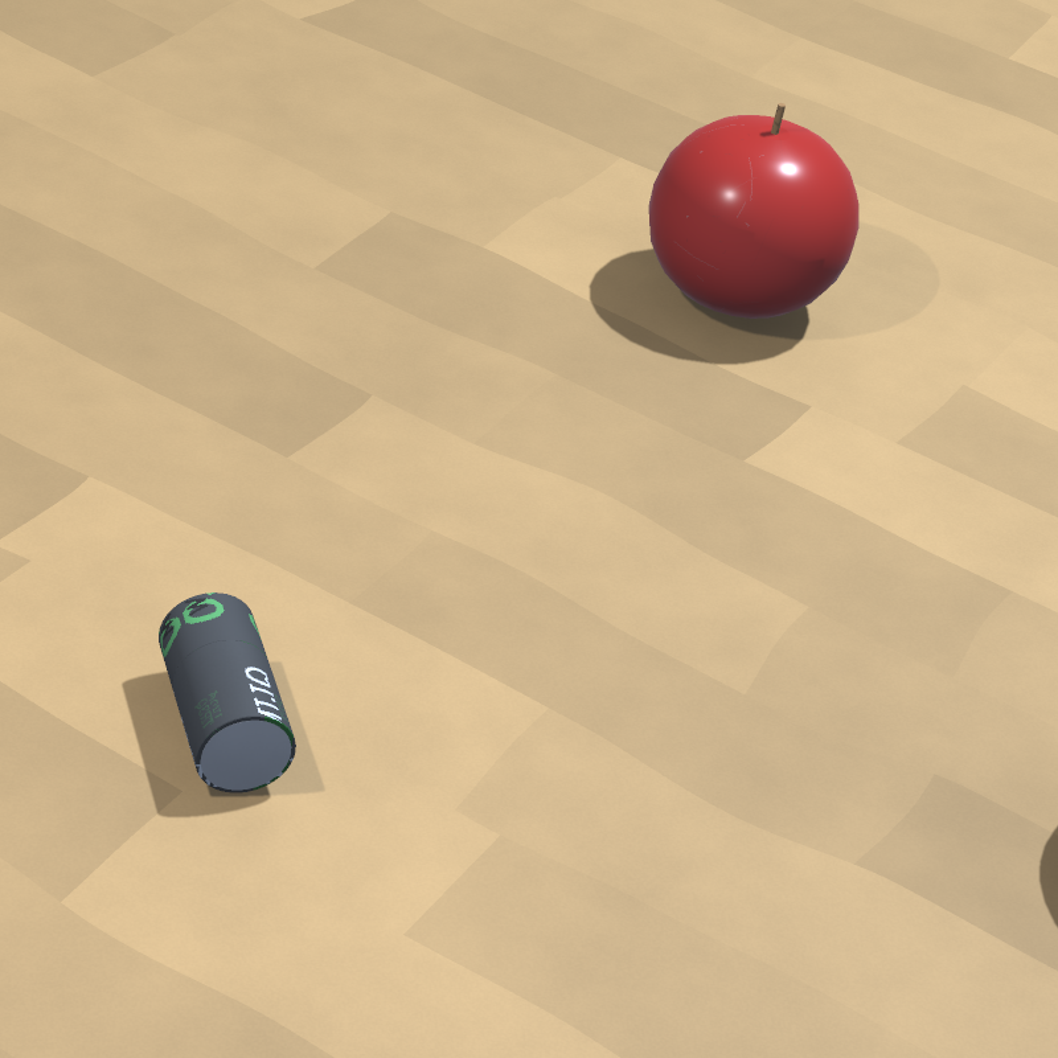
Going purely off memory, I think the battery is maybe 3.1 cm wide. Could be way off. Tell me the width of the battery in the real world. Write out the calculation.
Depth ≈ 74.1 cm
Edge pixels: (178, 708), (273, 676)
Span in the image = √((273 − 178)² + (708 − 676)²) = 100 px
Focal length ≈ 2910 px
Actual span = depth × span in the image / focal length = 74.1 × 100 / 2910 = 2.5 cm
